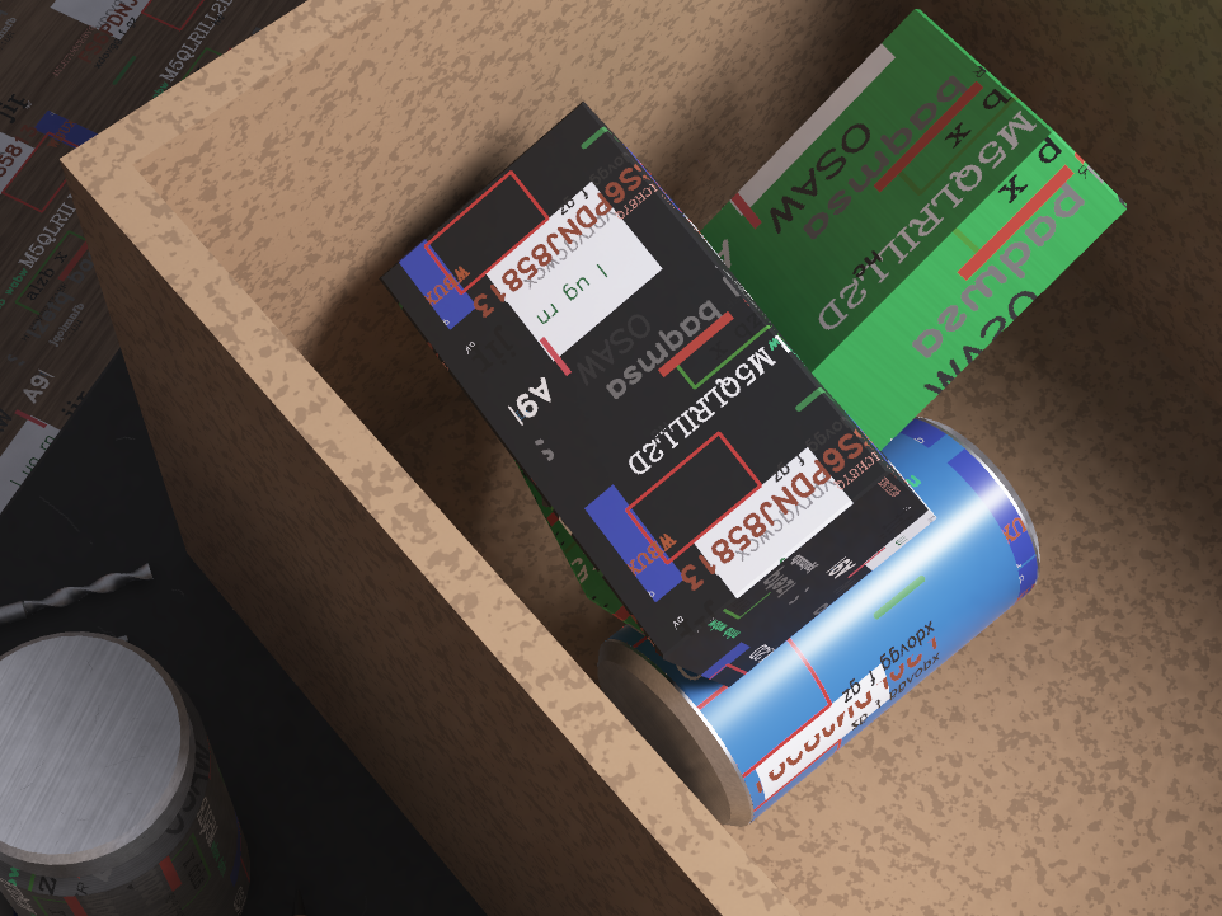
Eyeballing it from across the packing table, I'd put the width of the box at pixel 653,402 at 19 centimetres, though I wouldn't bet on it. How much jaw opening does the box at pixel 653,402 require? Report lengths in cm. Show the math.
Depth ≈ 59.1 cm
Edges: (539, 492), (759, 309)
Size in the image = √((759 - 539)² + (492 - 309)²) = 286 px
Focal length ≈ 2310 px
Real size = depth · size in the image / focal length = 59.1 · 286 / 2310 = 7.3 cm
